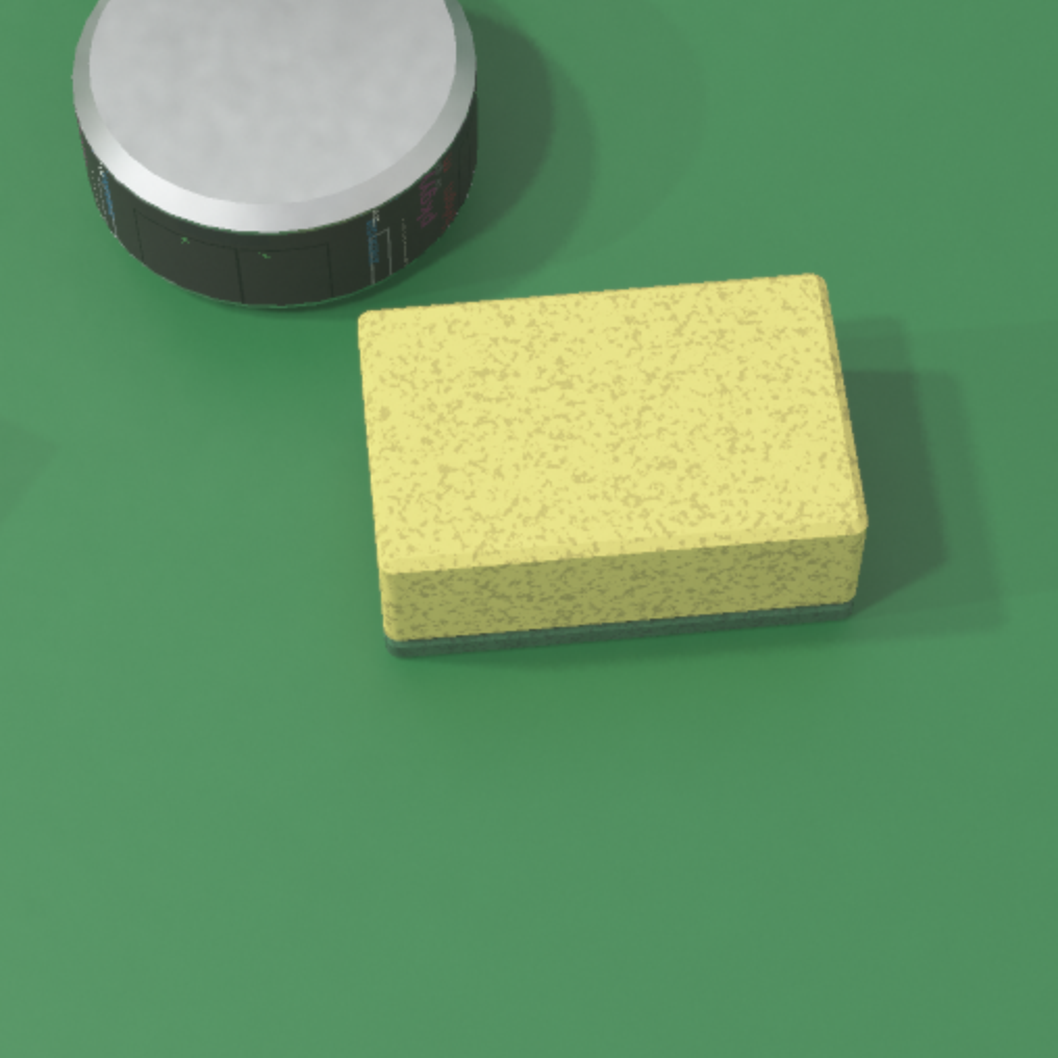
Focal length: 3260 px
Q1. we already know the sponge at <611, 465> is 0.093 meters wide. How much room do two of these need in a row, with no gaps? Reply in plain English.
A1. Going by the figure you gave, it's 0.186 meters.

